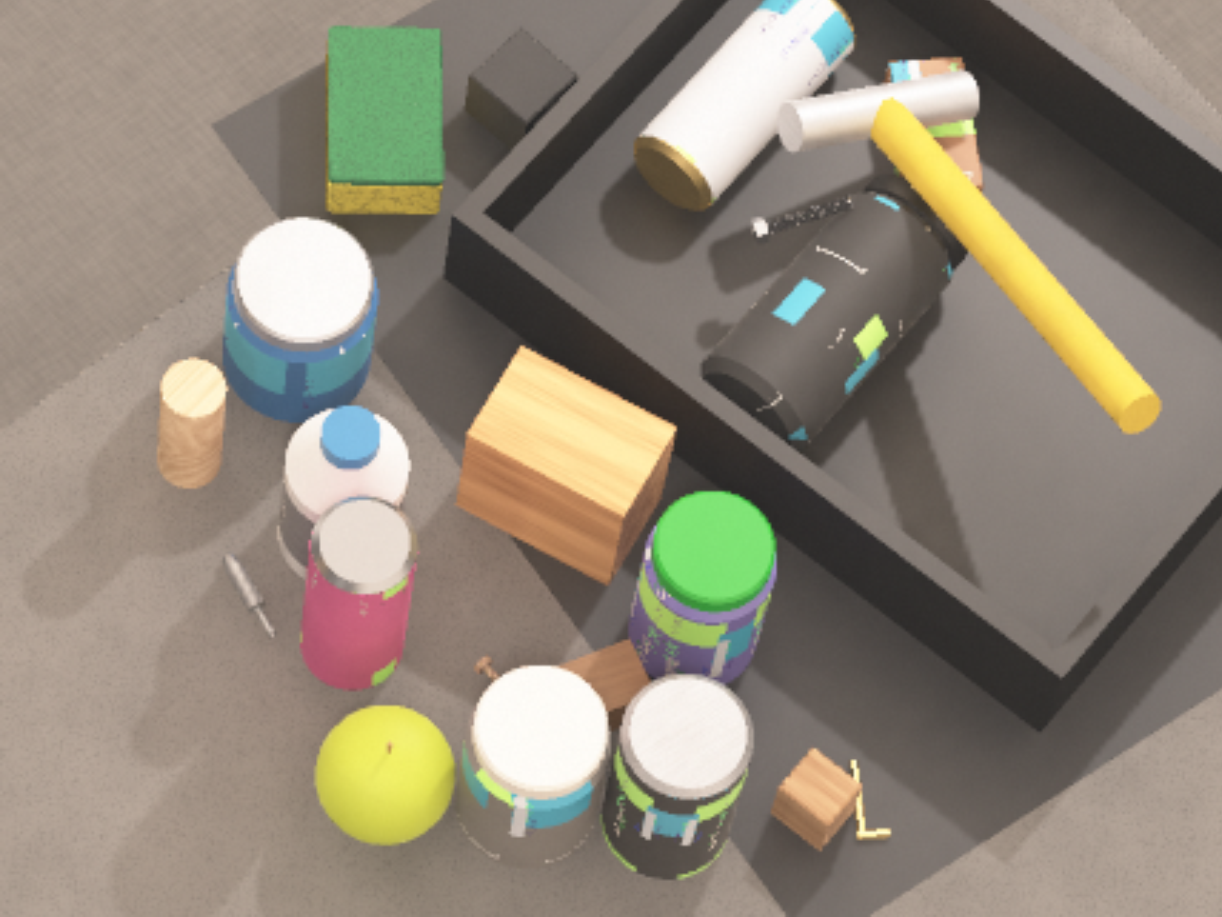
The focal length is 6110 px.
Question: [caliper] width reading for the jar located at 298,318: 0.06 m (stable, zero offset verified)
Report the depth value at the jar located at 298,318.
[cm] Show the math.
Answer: Physical size ≈ 6.0 cm (as stated)
Edges: (226, 319), (375, 319)
Apparent size = 375 - 226 = 149 px
Depth = focal length * physical size / apparent size = 6110 * 6.0 / 149 = 246.0 cm
